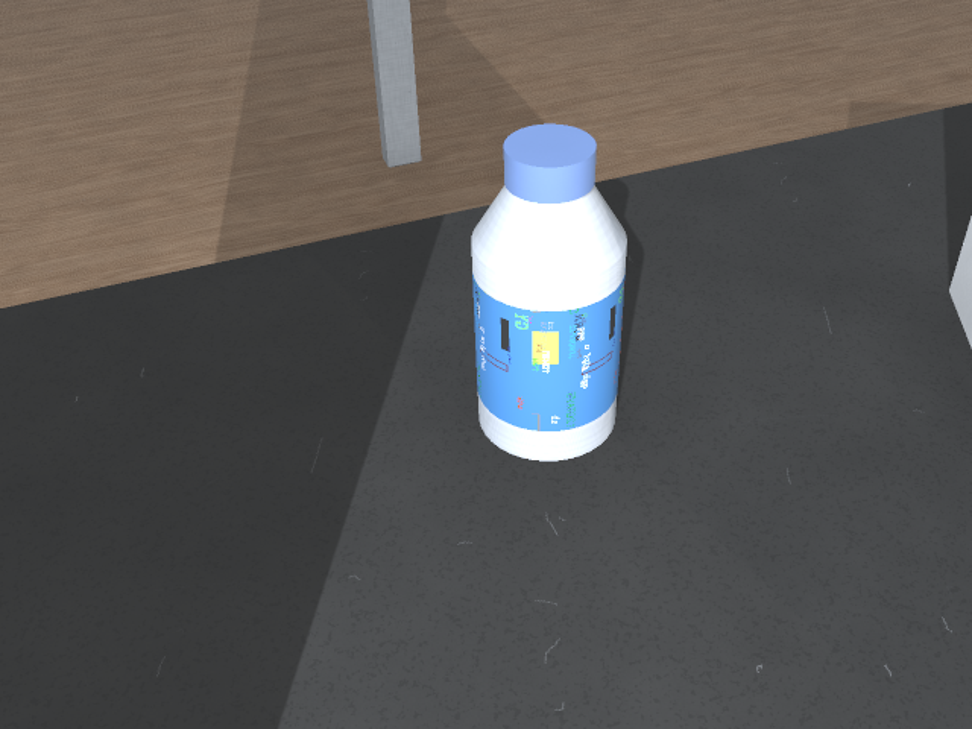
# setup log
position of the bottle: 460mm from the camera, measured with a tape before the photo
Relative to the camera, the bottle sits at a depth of 460mm.
